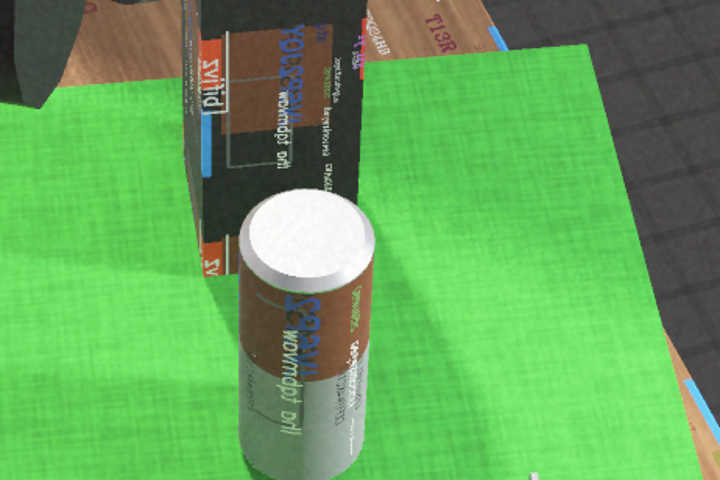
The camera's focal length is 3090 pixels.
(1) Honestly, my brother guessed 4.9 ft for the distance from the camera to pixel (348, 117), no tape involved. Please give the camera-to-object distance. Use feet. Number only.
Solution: 4.3
